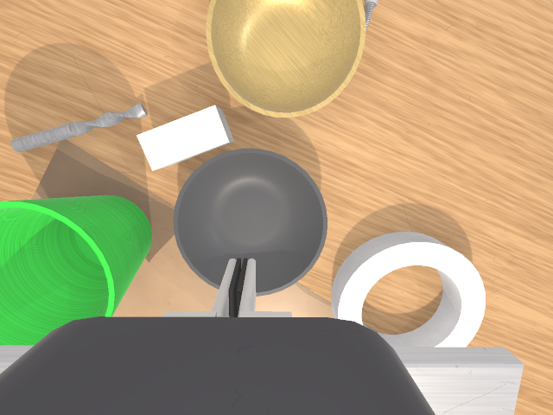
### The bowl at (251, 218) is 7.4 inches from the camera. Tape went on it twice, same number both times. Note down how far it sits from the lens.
7.4 inches

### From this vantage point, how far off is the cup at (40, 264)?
6.3 inches

